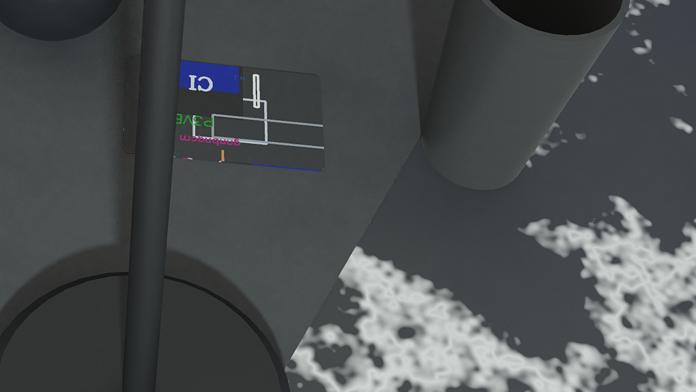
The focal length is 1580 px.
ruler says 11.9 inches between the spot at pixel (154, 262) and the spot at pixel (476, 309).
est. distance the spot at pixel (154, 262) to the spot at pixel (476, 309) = 11.9 inches
